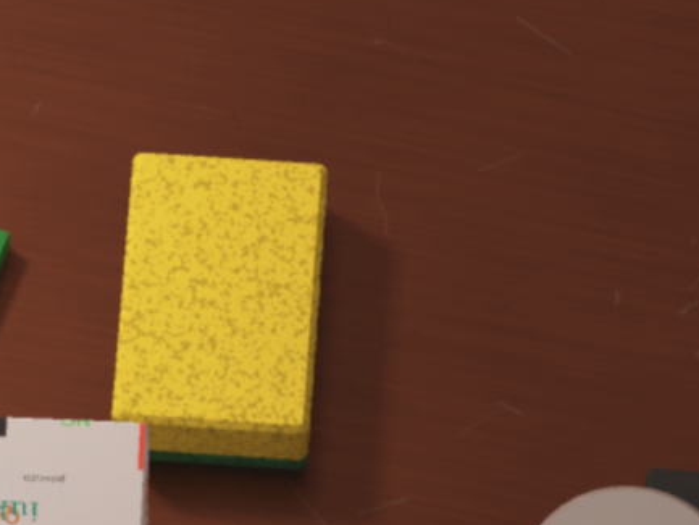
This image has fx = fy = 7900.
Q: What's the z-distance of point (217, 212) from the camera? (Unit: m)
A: about 2.39 m
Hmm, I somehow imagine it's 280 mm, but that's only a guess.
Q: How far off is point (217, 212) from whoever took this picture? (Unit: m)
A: about 2.39 m
